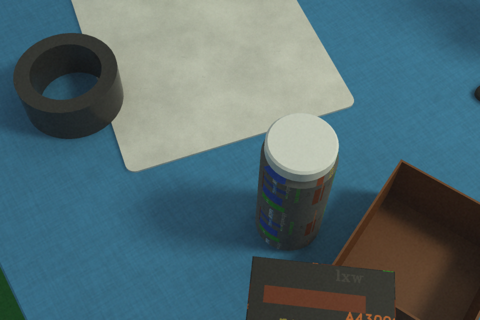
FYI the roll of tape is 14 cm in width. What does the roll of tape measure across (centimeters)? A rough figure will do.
14 cm
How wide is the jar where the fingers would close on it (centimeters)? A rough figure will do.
Around 8 cm
